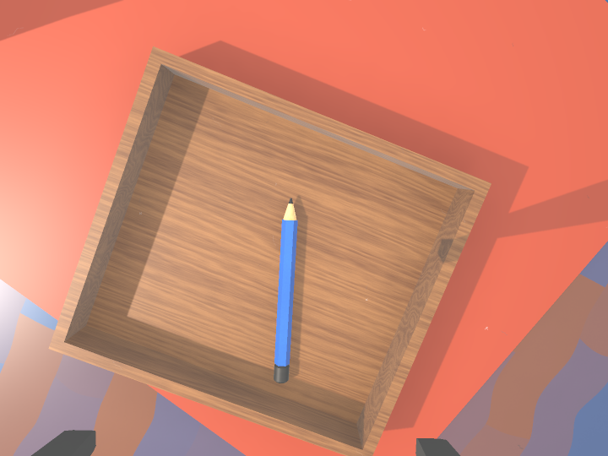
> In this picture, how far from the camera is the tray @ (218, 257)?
Approximately 23.9 centimetres.
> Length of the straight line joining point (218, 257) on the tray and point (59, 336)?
They're about 7.9 centimetres apart.
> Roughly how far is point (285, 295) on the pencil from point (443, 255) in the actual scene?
Roughly 7.6 centimetres in a straight line.
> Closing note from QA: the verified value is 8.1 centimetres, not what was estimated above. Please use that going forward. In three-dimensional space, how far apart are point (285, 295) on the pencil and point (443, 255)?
No need to estimate: it's 8.1 centimetres.
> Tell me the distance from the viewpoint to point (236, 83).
21.9 centimetres from the camera.
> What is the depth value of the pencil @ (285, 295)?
The camera is 24.9 centimetres from the pencil @ (285, 295).
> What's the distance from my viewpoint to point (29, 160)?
24.9 centimetres from the camera.
